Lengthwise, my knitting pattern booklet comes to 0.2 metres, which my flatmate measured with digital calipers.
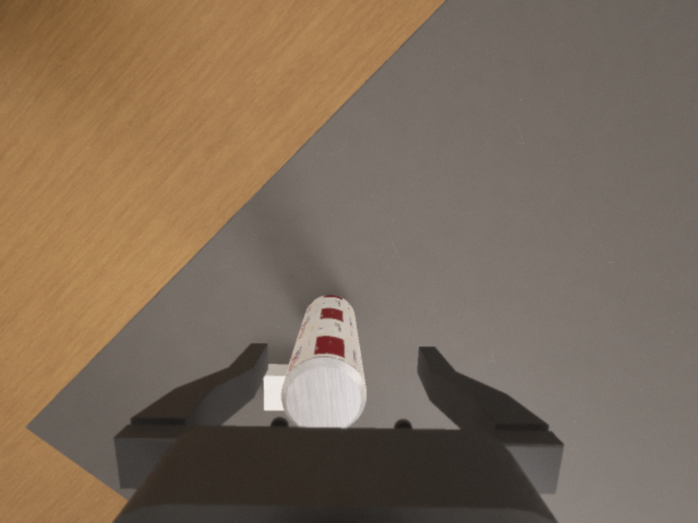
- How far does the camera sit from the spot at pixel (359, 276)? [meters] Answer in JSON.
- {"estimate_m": 0.295}
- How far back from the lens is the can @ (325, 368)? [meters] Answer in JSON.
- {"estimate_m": 0.166}
